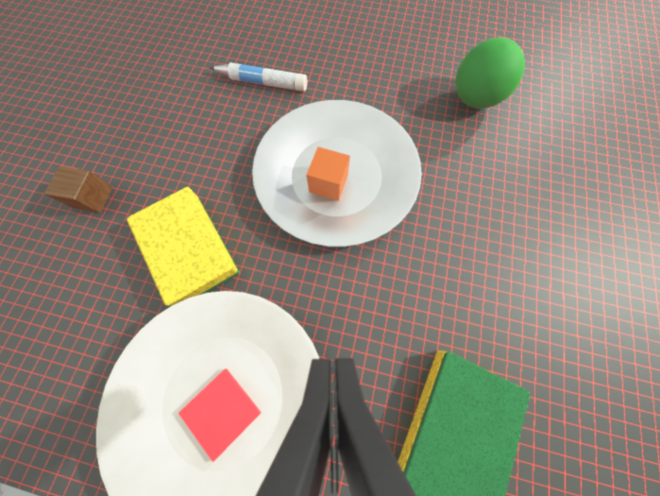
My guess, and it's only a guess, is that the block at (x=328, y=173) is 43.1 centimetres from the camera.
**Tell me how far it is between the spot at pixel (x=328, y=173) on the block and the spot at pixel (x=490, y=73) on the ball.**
I get 19.7 centimetres.

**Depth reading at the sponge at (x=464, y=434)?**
It's 21 centimetres away.

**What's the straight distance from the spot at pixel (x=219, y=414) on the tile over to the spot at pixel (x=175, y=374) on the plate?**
I get 5.4 centimetres.

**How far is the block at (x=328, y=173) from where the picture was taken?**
It's roughly 26.4 centimetres from the lens.

